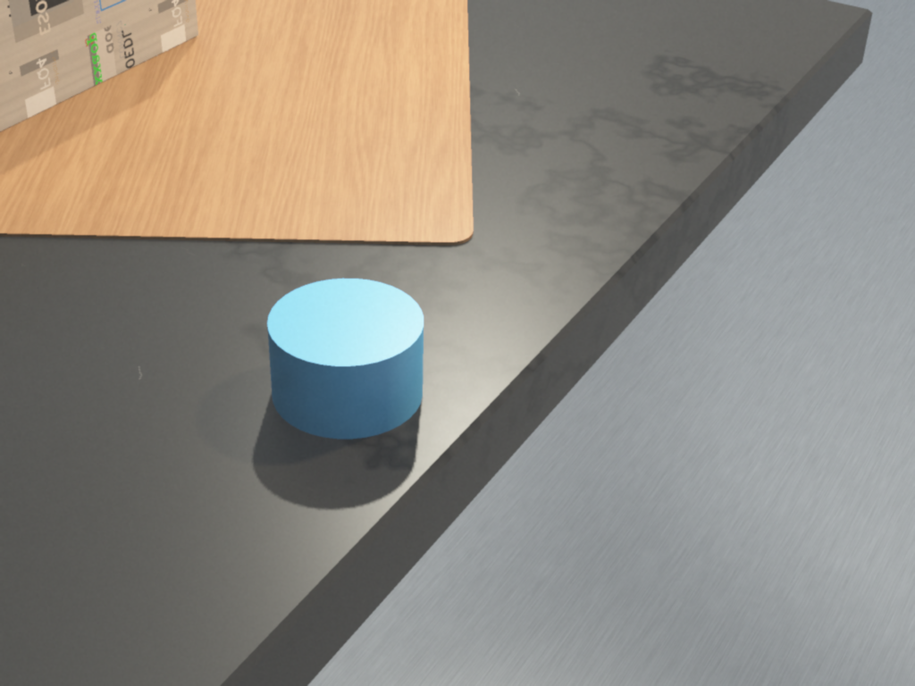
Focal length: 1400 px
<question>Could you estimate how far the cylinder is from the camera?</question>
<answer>It's 37.1 centimetres away.</answer>
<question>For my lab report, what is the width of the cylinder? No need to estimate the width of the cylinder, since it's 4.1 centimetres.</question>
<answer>4.1 centimetres wide.</answer>
